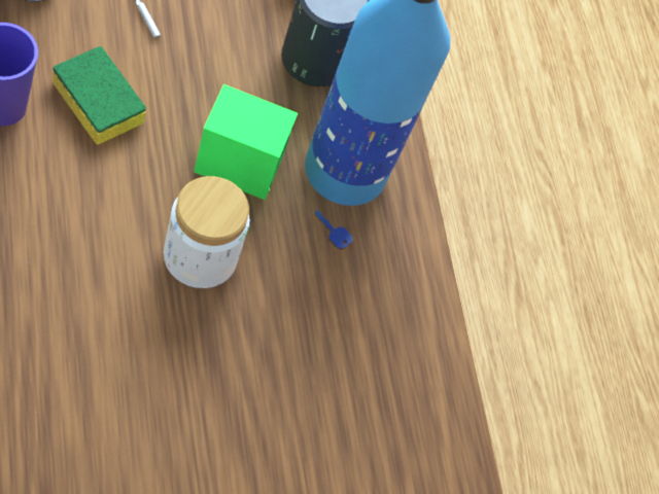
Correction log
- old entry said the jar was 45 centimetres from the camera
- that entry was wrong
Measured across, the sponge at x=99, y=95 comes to 6 centimetres.
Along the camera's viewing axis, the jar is 119.1 centimetres out.
